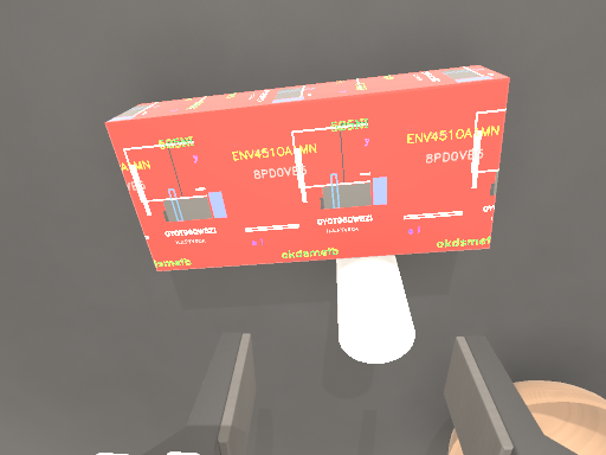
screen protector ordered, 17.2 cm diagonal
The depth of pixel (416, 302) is 24 cm.
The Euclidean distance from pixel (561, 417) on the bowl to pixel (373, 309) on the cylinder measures 21 cm.
